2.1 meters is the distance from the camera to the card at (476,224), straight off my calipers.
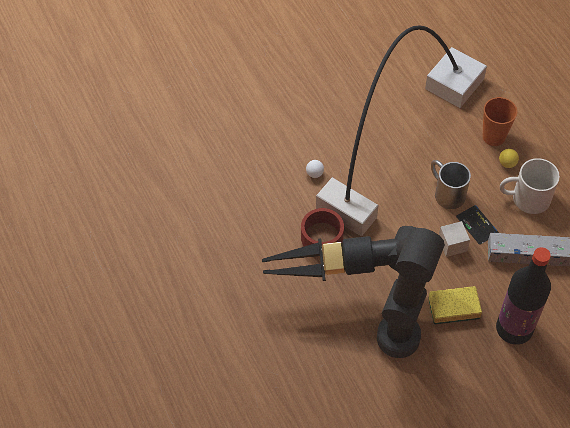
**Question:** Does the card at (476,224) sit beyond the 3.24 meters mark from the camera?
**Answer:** No.

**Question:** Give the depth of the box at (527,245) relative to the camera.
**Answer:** 2.03 meters.

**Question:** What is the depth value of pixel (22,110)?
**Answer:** 2.26 meters.

